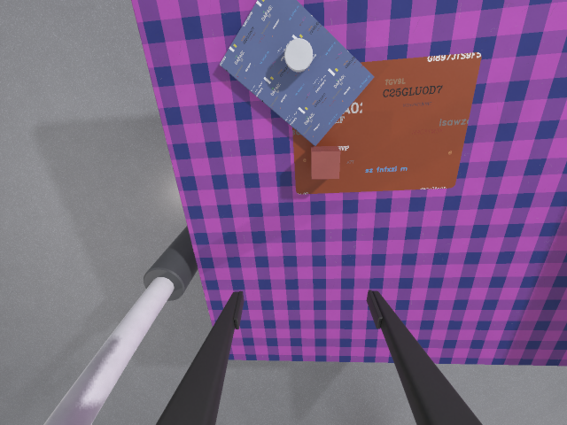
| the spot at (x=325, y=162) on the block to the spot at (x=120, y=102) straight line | 104 centimeters |
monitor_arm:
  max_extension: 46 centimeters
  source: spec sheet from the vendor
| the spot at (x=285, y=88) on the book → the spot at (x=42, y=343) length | 232 centimeters |
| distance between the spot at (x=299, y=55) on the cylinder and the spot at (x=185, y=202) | 32 centimeters |
